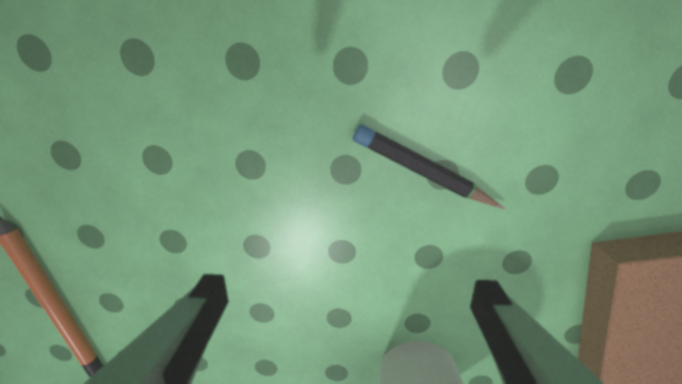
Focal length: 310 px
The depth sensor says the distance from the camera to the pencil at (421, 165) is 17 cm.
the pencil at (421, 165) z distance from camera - 17 cm
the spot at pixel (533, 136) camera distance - 17 cm
